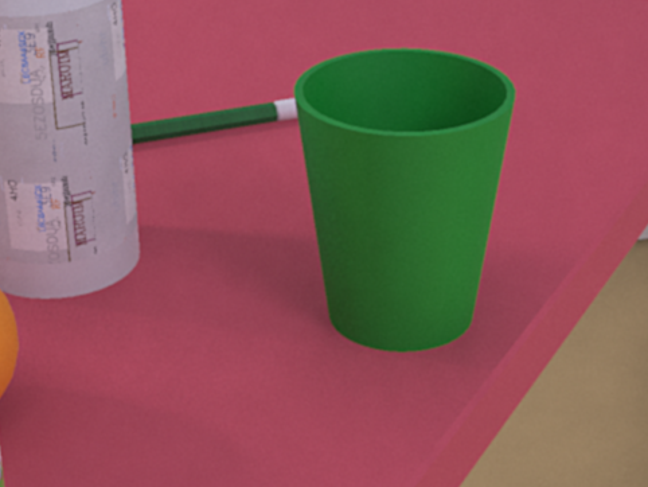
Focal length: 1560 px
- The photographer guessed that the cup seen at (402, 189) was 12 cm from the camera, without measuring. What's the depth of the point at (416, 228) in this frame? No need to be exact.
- 53 cm
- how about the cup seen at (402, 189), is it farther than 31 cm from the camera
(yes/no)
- yes
